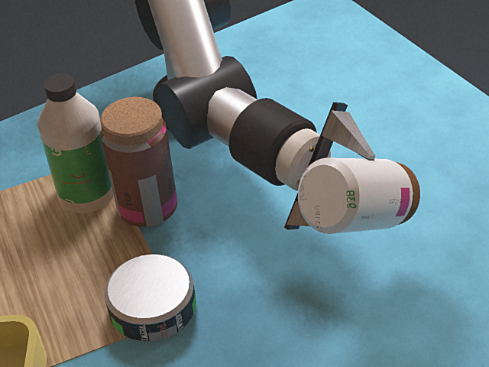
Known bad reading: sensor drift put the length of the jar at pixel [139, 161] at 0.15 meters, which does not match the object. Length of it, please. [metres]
0.139

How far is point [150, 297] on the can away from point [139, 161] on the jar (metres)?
0.136

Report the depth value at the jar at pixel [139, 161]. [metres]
0.876

